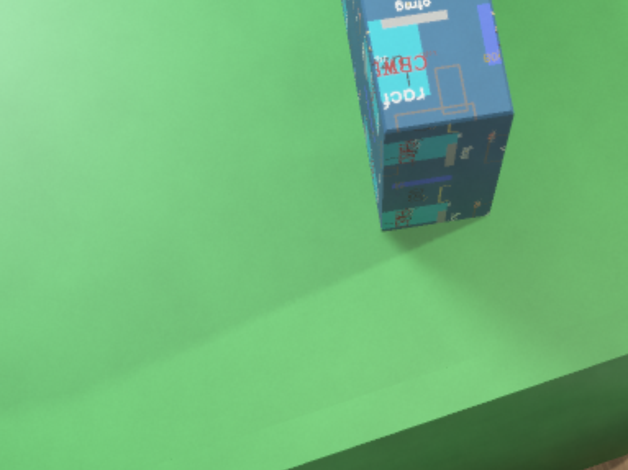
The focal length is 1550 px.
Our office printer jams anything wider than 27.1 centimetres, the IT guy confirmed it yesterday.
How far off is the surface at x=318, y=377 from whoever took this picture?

Around 48.5 centimetres

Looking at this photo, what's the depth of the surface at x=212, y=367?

Around 48.7 centimetres

